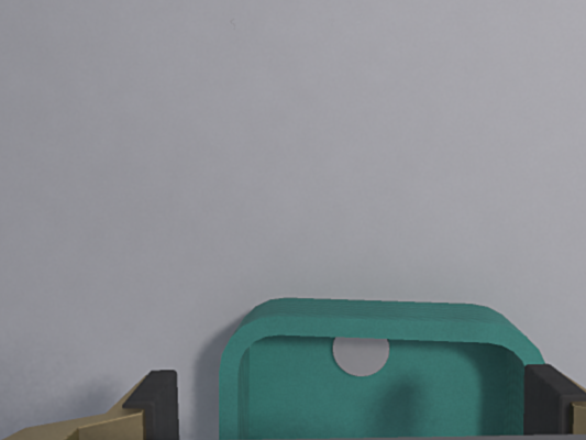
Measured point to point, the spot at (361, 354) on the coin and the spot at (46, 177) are 6in apart.
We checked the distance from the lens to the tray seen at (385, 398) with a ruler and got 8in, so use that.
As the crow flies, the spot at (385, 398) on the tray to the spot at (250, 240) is 3in.
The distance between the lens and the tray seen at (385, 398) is 8in.
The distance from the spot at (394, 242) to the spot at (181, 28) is 5in.
